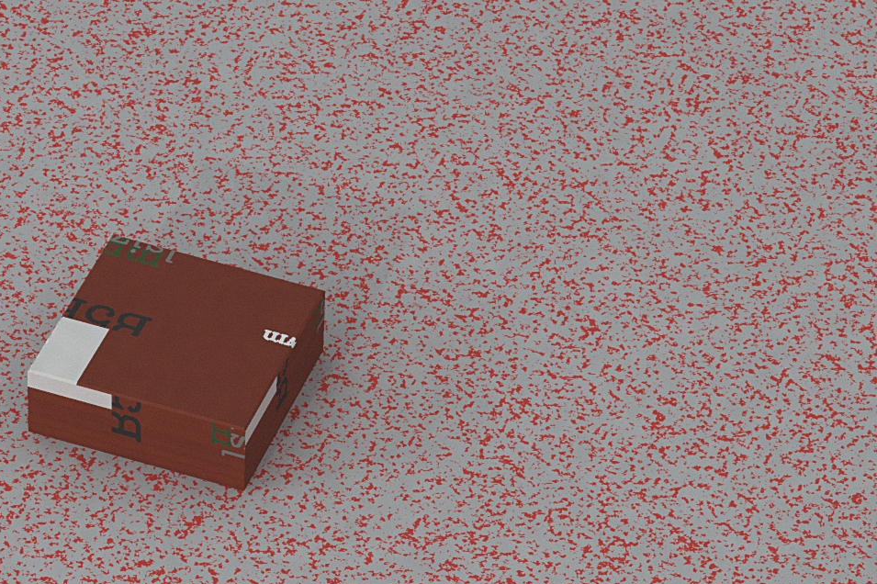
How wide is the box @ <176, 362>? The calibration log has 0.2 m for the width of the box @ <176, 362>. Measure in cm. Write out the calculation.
Physical size ≈ 20.0 cm (as stated)
Answer: 20.0 cm
